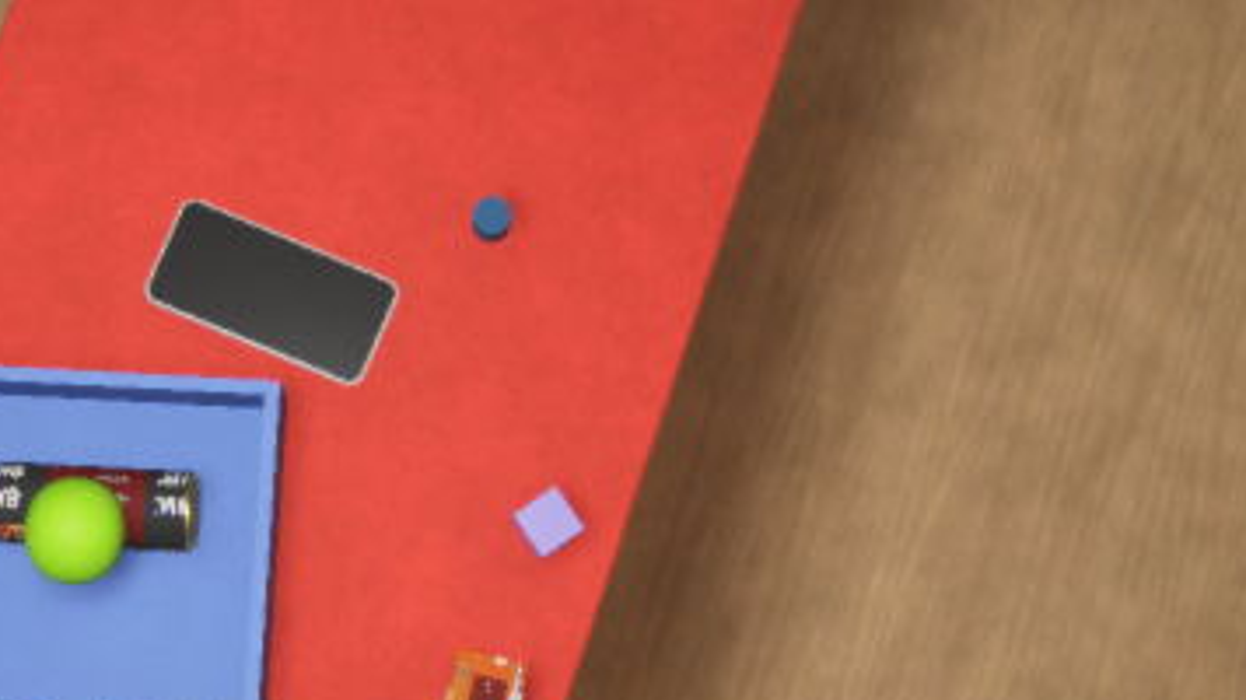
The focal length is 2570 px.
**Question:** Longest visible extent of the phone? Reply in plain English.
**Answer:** The overall length of the phone works out to 0.16m.

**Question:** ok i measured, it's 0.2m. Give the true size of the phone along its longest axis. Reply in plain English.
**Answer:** The overall length of the phone works out to 0.2m.

